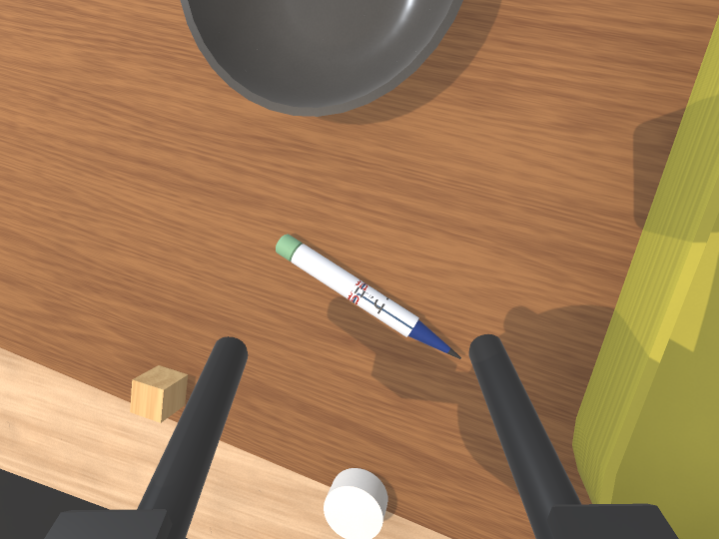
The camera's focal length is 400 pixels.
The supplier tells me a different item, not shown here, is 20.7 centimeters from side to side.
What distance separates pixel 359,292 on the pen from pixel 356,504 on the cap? 9.7 centimeters
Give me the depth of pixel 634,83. 14.2 centimeters
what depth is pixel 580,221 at 15.3 centimeters
